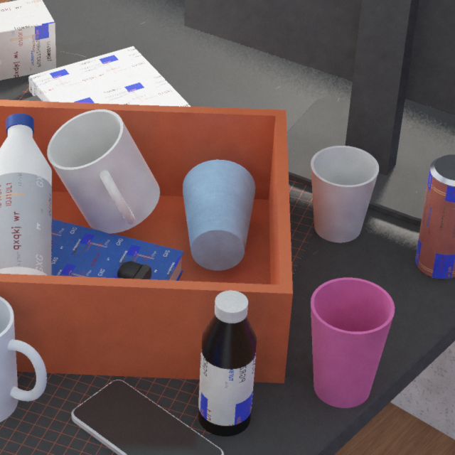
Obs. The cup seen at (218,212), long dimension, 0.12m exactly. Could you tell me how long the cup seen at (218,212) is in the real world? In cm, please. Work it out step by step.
Physical size = 12.0 cm (your figure)
Answer: 12.0 cm
